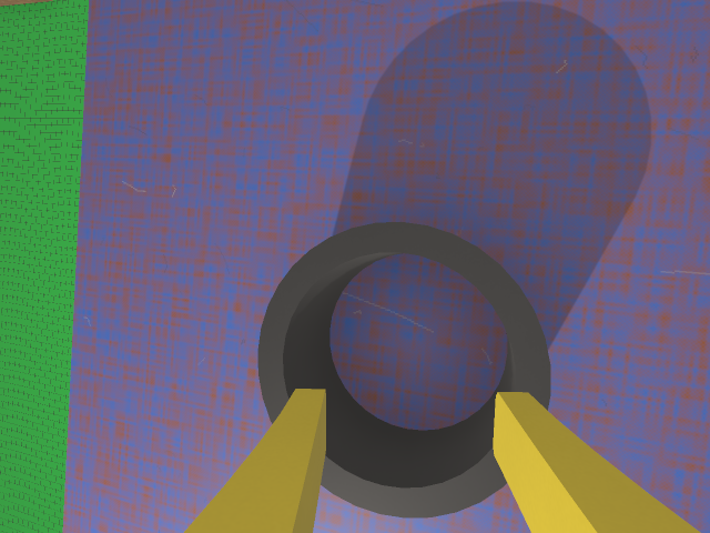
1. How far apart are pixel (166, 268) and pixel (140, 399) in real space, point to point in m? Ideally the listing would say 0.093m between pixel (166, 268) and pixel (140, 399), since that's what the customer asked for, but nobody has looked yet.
0.071m
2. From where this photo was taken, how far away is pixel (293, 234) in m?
0.201m
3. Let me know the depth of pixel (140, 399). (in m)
0.229m
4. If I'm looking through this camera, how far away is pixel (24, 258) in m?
1.265m
